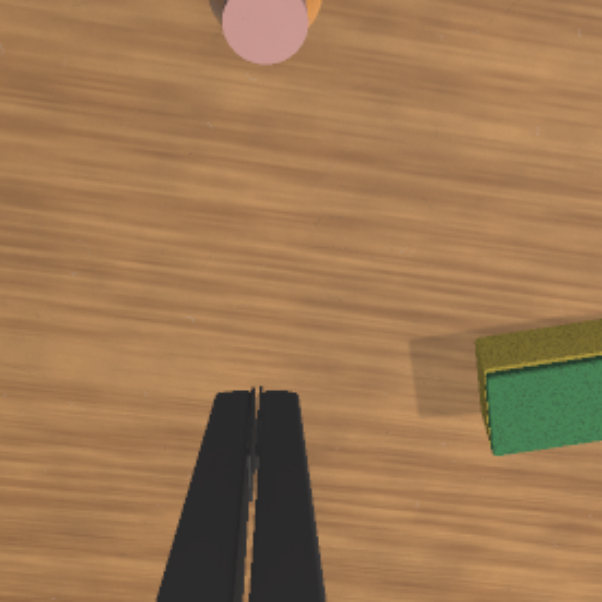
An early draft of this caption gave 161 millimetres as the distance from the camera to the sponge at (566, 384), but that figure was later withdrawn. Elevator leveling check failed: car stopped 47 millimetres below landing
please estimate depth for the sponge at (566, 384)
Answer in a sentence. The z-distance from the camera to the sponge at (566, 384) is 556 millimetres.
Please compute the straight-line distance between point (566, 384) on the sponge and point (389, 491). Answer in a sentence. A string stretched from point (566, 384) on the sponge to point (389, 491) would measure 151 millimetres.
